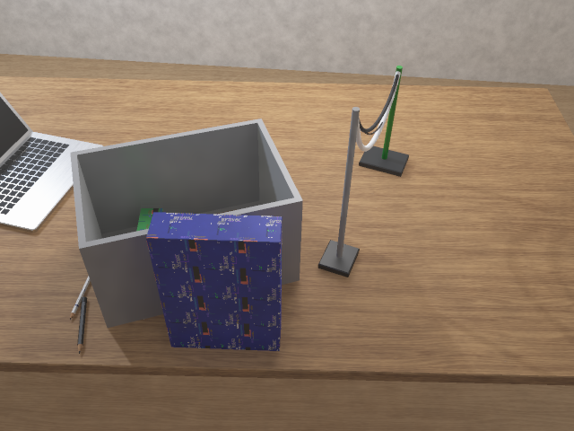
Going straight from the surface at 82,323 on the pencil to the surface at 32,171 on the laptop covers 49 centimeters.
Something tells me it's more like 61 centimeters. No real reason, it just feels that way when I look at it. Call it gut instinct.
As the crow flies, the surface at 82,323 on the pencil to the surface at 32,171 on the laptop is 49 centimeters.
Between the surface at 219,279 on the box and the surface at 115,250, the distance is 19 centimeters.
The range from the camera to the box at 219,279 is 91 centimeters.
